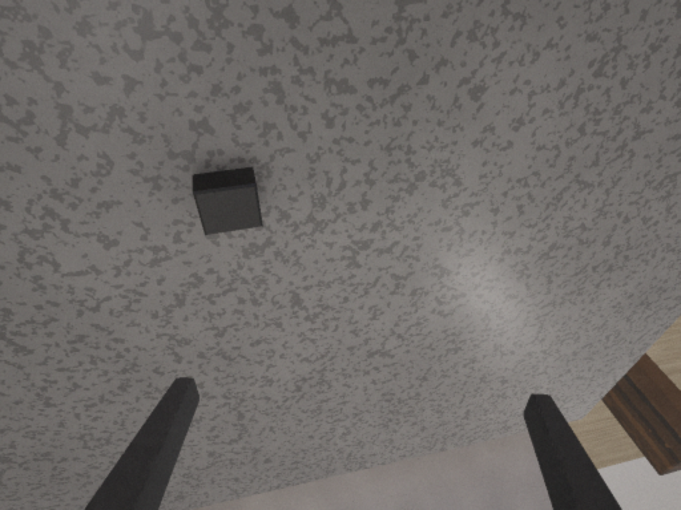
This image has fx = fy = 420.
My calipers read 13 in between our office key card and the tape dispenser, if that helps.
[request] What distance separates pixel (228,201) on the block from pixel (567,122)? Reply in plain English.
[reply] Roughly 7.9 in.
